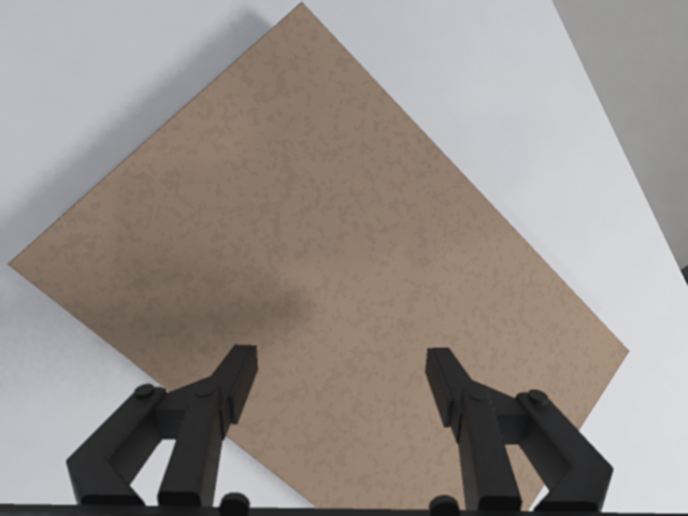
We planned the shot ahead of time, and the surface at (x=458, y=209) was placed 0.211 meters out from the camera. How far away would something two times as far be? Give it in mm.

Going by the figure you gave, it's 422 mm.

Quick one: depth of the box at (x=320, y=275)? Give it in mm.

Depth: 190 mm.

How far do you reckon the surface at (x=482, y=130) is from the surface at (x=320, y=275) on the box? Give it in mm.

162 mm

